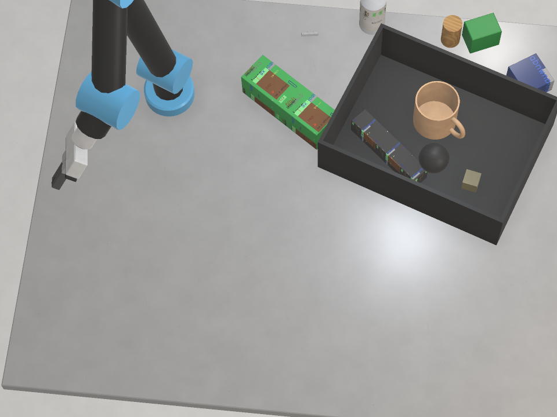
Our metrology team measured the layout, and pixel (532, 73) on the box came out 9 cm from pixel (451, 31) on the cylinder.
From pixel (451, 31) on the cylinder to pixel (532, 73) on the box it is 9 cm.
